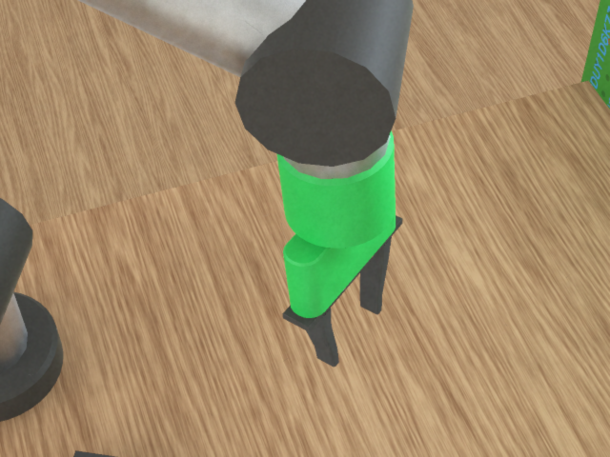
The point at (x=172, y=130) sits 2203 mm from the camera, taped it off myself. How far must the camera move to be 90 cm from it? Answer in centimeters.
130.3
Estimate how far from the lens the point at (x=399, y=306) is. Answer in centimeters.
102.5
